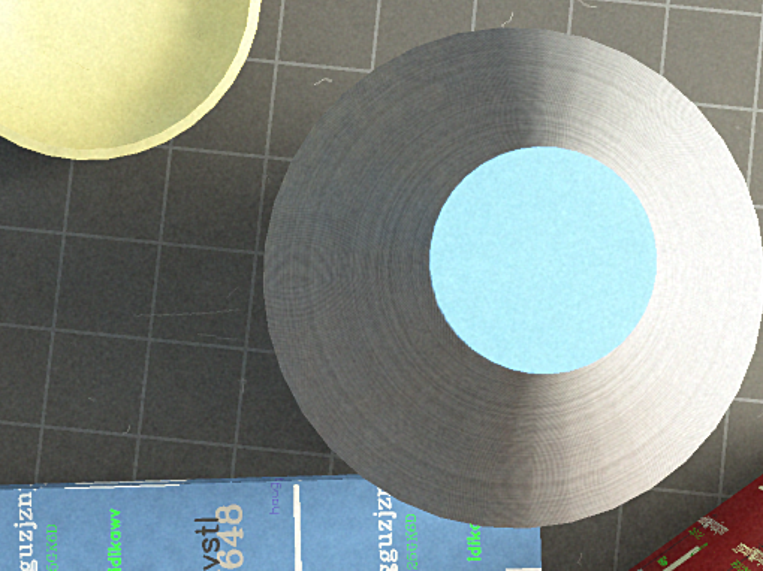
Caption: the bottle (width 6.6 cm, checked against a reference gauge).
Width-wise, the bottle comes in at 6.6 cm.
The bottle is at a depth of 18.1 cm.
